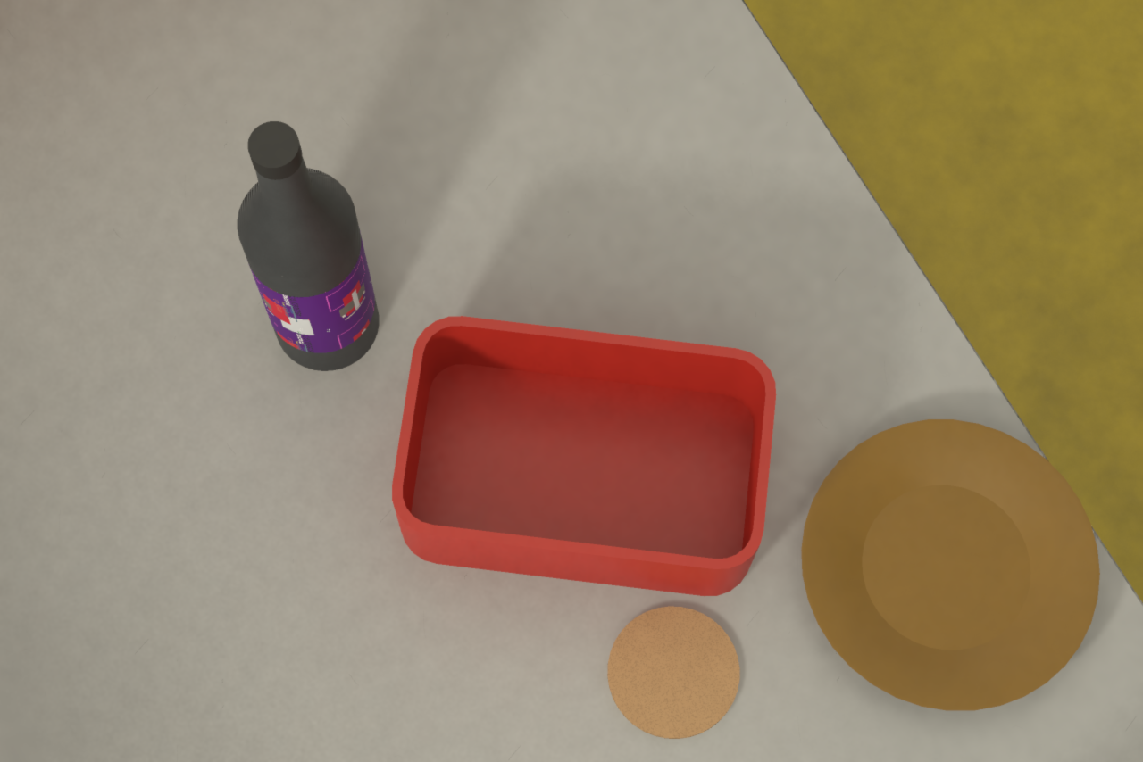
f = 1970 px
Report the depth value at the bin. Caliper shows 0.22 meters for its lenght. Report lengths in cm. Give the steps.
Physical span = 22.0 cm, as given
Endpoints: (400, 434), (768, 477)
Span in pixels = √((768 - 400)² + (477 - 434)²) = 371 px
Depth = focal length · physical span / span in pixels = 1970 · 22.0 / 371 = 116.8 cm
